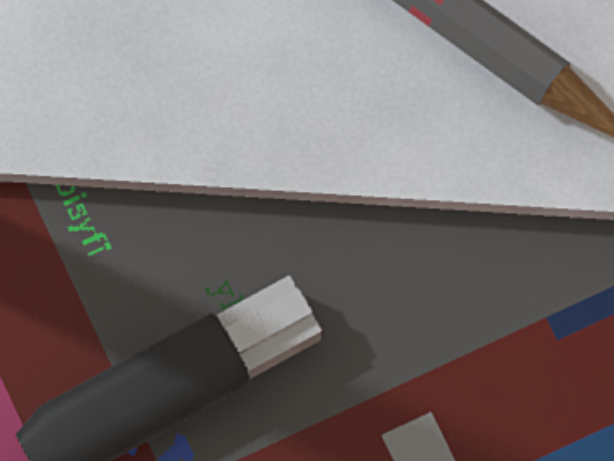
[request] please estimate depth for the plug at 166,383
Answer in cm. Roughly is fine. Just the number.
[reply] 69
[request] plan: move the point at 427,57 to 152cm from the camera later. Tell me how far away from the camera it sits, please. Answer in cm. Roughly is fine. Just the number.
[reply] 71
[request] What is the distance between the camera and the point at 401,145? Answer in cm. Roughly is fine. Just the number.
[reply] 71
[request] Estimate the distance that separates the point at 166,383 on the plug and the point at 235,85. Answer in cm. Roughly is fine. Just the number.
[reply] 6
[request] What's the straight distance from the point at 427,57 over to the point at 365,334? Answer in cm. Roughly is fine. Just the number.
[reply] 5
